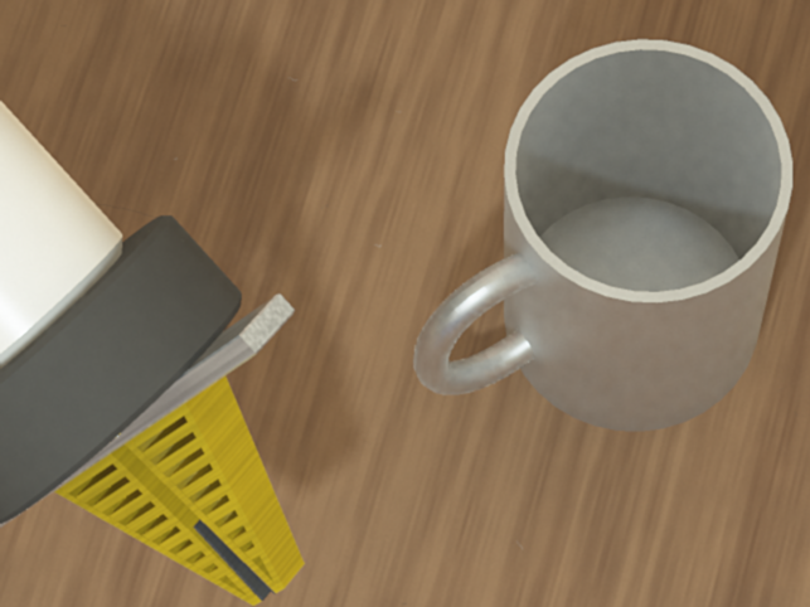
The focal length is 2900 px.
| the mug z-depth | 0.89 metres |
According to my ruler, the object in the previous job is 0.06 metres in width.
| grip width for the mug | 0.08 metres |
